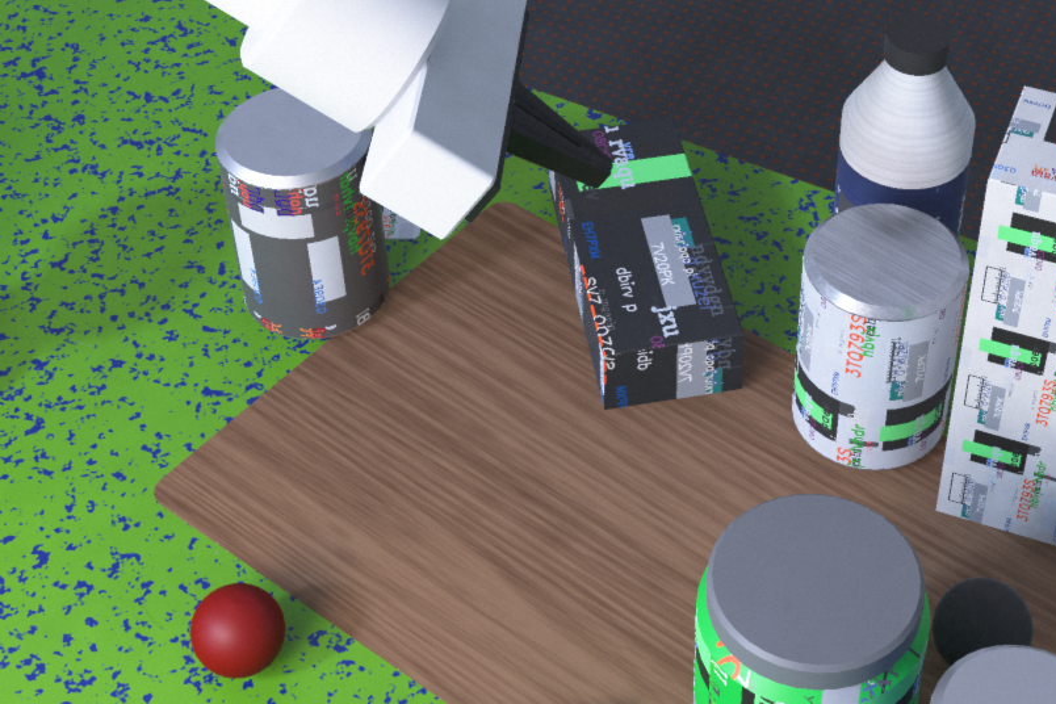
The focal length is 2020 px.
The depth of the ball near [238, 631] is 84cm.
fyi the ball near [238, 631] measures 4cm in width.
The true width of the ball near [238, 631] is 4cm.
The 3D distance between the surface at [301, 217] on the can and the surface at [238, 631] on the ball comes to 21cm.
